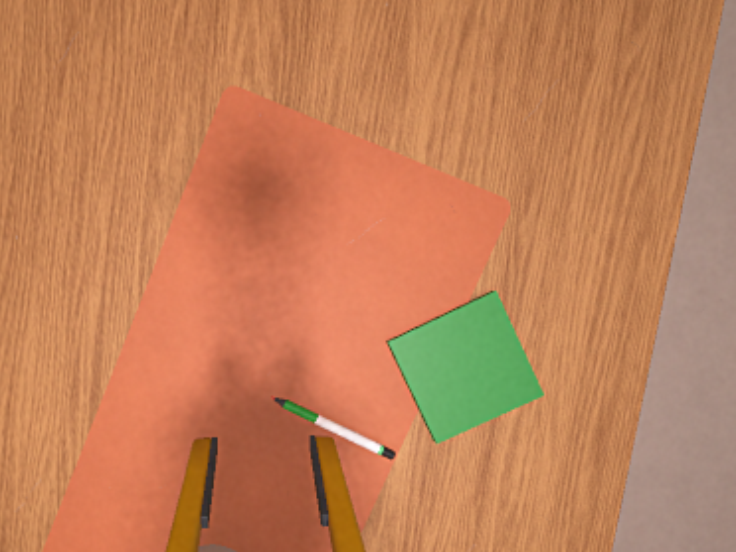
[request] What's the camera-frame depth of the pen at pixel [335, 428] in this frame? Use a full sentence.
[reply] In camera coordinates, the pen at pixel [335, 428] has a depth of 324 millimetres.
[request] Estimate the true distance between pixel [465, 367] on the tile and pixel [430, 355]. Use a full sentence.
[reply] Measured in 3D, the distance from pixel [465, 367] on the tile to pixel [430, 355] is 26 millimetres.
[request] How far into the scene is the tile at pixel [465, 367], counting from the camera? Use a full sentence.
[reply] In camera coordinates, the tile at pixel [465, 367] has a depth of 342 millimetres.
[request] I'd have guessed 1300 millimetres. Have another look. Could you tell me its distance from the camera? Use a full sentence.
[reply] The tile at pixel [465, 367] is at a depth of 342 millimetres.
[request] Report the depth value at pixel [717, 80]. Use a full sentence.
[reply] Seen from the camera, pixel [717, 80] lies at a depth of 1378 millimetres.
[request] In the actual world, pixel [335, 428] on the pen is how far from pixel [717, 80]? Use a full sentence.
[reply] Between pixel [335, 428] on the pen and pixel [717, 80], the distance is 1416 millimetres.
